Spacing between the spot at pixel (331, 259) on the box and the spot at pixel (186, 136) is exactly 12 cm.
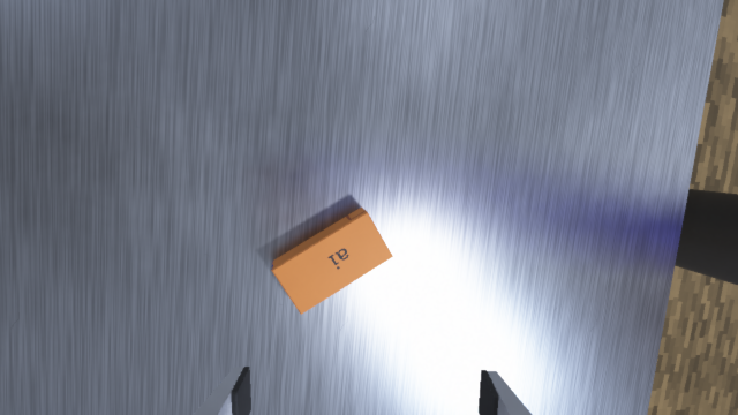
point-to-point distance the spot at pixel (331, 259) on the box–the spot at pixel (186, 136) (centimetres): 12
